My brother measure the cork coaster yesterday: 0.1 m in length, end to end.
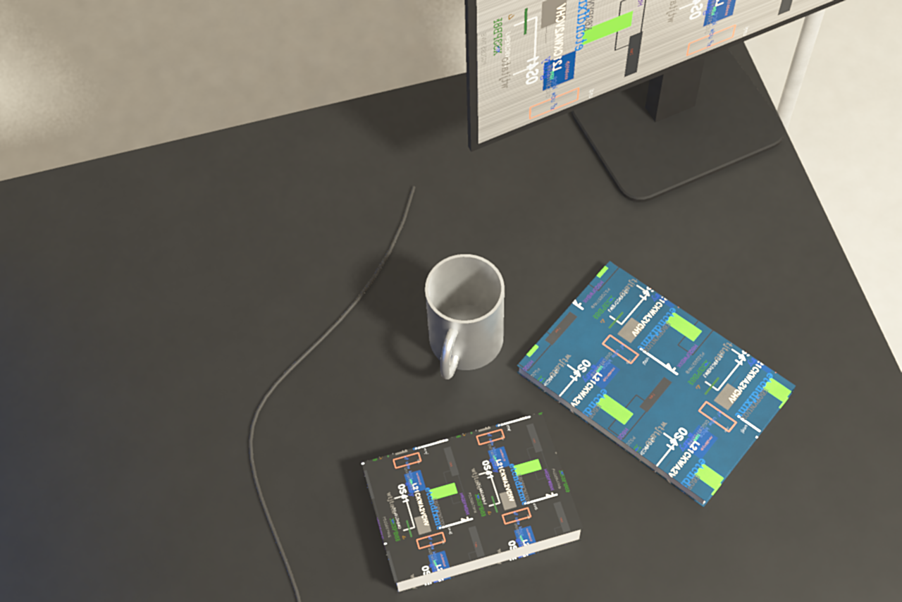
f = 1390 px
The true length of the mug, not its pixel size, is 0.13 m.
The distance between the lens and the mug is 1.56 m.
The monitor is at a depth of 1.5 m.
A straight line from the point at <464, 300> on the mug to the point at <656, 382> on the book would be 0.23 m long.
